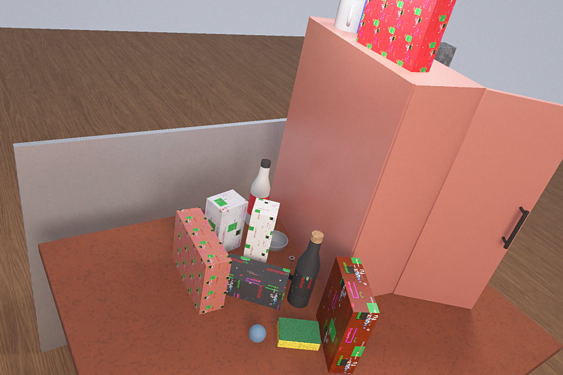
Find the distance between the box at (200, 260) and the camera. 1066 mm
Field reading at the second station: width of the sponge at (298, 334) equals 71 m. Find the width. It looks closer to 71 mm, so I'd double-check that 71 m.
